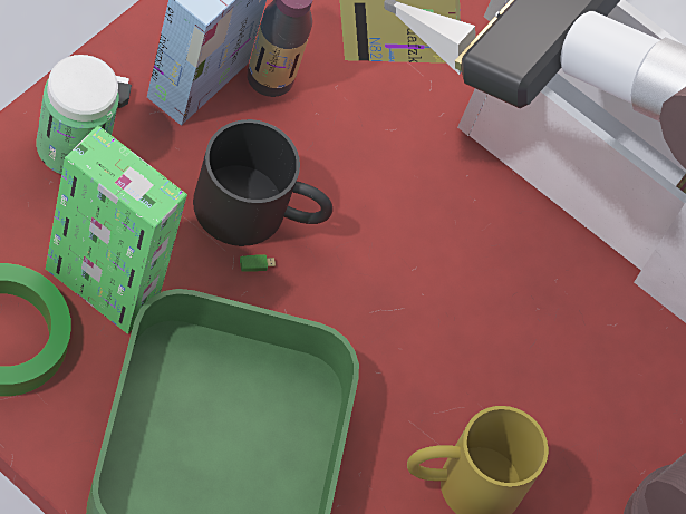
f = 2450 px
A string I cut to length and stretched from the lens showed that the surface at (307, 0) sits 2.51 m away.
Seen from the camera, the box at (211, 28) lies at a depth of 2.45 m.
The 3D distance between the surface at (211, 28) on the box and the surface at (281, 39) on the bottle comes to 0.11 m.
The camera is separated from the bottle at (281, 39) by 2.54 m.
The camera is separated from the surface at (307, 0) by 2.51 m.
